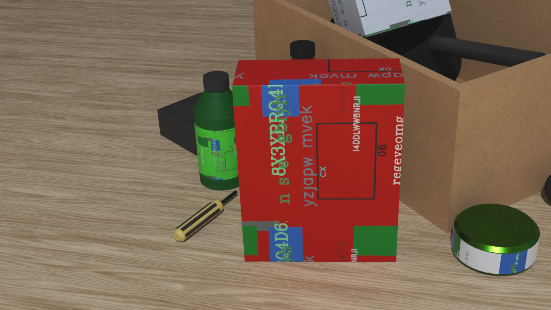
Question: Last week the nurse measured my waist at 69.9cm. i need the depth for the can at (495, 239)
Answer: 75.9cm

